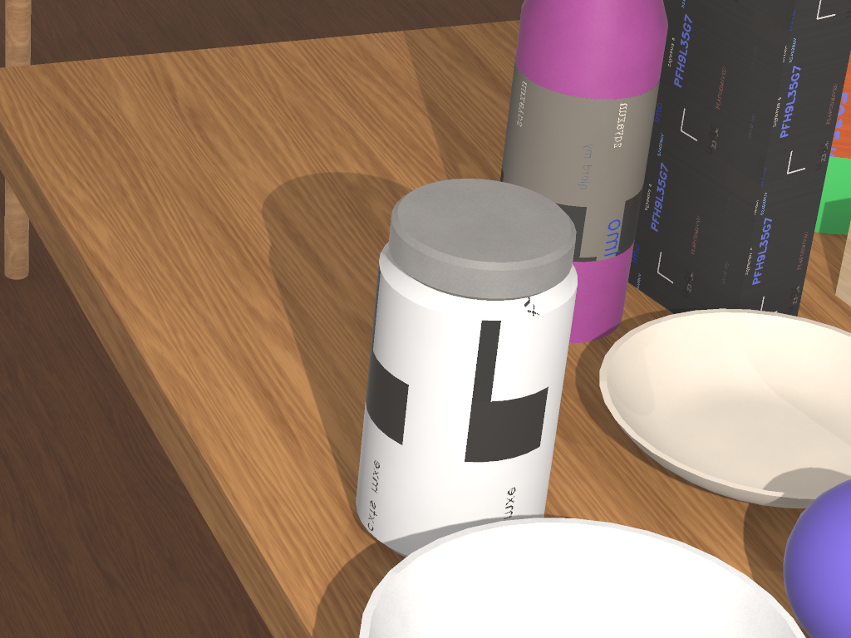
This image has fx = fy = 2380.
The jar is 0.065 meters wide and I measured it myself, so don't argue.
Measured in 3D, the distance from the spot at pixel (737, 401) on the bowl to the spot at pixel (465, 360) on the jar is 0.188 meters.
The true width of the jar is 0.065 meters.
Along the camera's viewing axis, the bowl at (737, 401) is 0.922 meters out.
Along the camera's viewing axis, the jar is 0.769 meters out.
